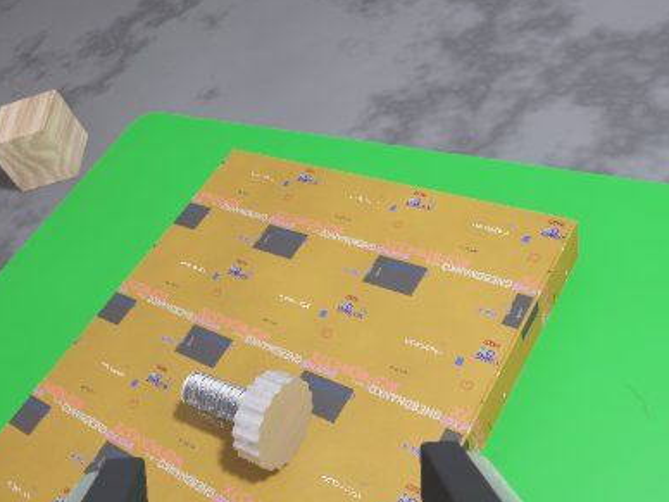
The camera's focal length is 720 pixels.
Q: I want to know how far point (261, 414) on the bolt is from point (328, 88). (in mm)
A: 222mm
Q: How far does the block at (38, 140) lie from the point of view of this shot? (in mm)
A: 375mm
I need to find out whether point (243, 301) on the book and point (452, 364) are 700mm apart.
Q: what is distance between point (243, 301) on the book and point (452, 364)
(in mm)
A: 85mm
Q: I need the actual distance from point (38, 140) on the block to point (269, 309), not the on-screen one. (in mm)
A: 192mm
